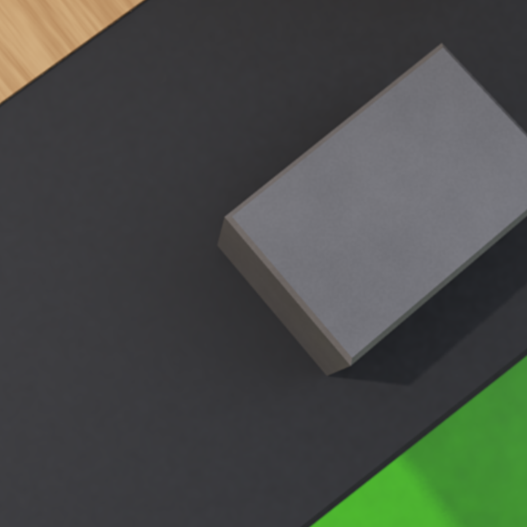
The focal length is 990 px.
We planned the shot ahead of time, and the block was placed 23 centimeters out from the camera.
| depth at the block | 23 centimeters |
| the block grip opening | 4.4 centimeters |
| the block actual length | 7.4 centimeters |
